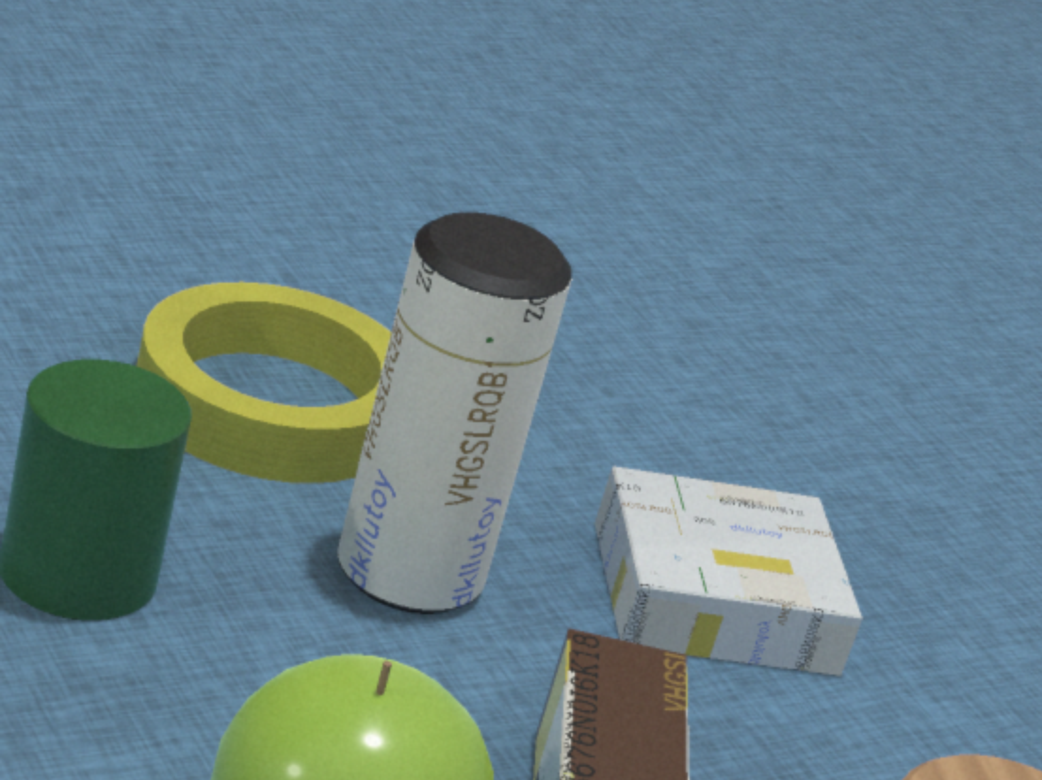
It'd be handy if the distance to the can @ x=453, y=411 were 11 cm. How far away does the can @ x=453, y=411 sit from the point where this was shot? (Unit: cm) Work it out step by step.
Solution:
Physical size: about 14.0 cm
Endpoints: (404, 611), (503, 216)
Size in the image = sqrt((503 - 404)^2 + (611 - 216)^2) = 407 px
Focal length: about 2500 px
Depth = focal length * physical size / size in the image = 2500 * 14.0 / 407 = 86.0 cm
